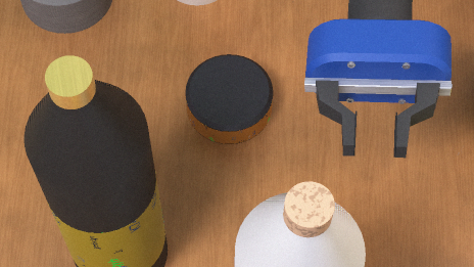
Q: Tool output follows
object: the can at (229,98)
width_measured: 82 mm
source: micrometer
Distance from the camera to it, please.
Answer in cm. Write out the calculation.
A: True size = 8.2 cm (your figure)
Edge pixels: (186, 99), (272, 99)
Size in pixels = 272 - 186 = 86 px
Focal length ~ 930 px
Depth = focal length * true size / size in pixels = 930 * 8.2 / 86 = 88.7 cm
